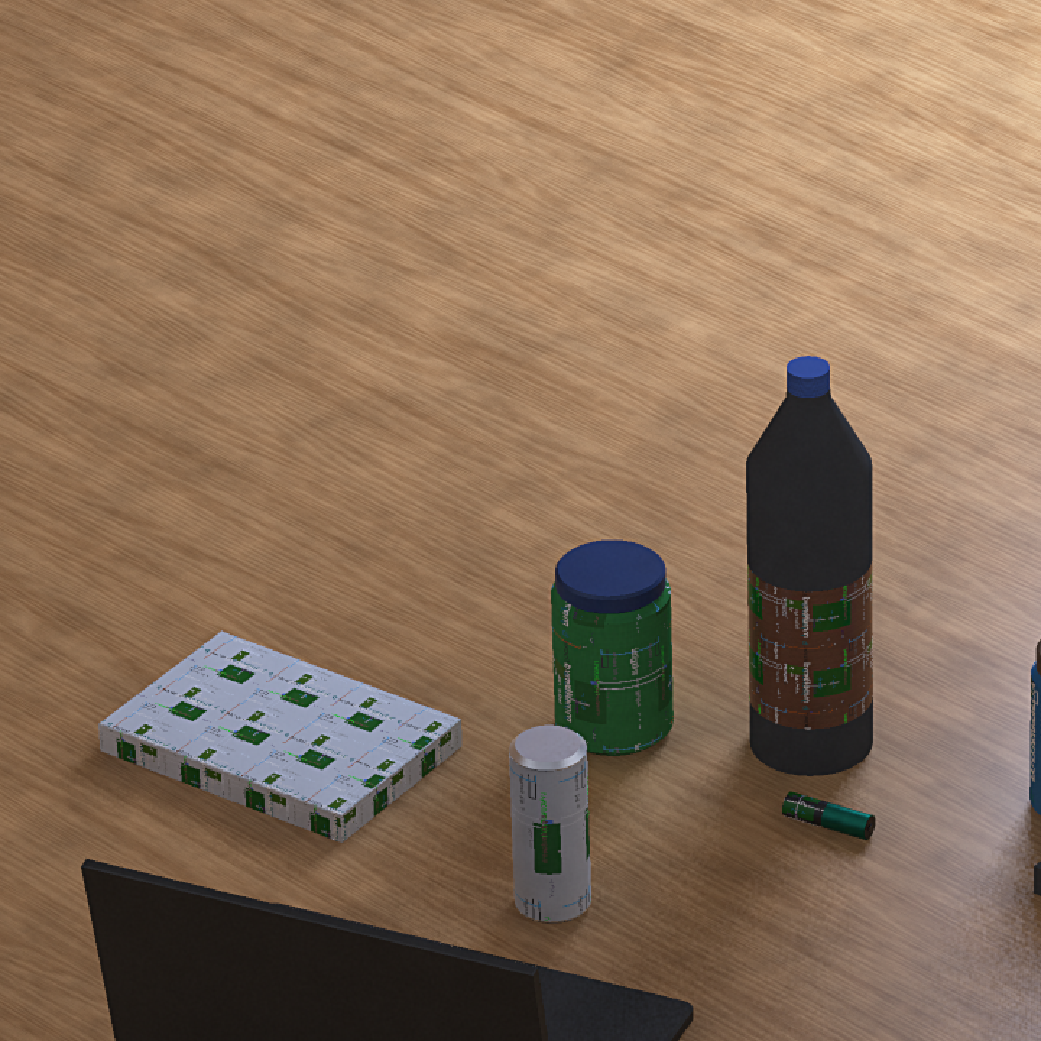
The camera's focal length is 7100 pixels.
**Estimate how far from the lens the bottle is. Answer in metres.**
About 4.94 m from the camera.

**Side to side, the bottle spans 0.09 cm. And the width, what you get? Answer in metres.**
0.09 cm can't be right. It looks like about 0.09 m.

